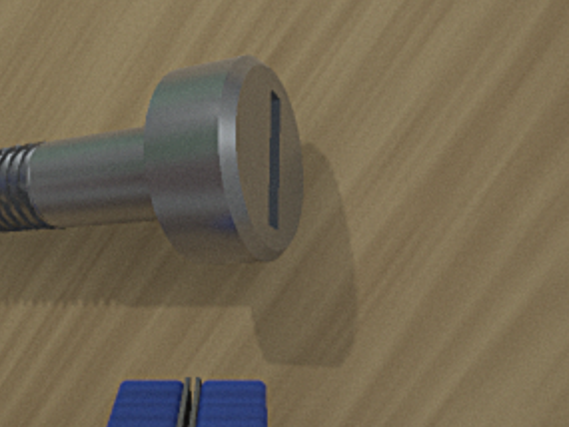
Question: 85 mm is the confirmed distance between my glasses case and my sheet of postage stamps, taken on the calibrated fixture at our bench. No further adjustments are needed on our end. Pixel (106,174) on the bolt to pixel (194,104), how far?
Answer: ~27 mm

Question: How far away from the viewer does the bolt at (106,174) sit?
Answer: ~102 mm

